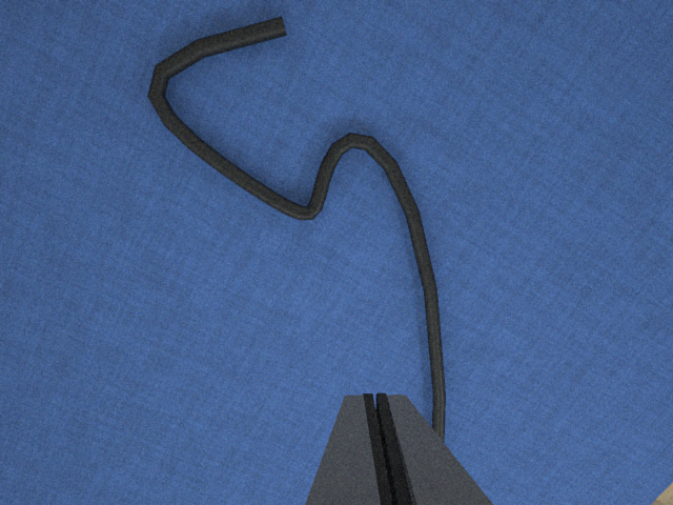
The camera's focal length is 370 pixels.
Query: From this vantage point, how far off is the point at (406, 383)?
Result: 0.166 metres
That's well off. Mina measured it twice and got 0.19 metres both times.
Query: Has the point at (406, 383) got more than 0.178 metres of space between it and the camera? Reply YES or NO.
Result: YES
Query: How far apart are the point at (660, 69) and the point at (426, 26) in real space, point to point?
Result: 0.1 metres
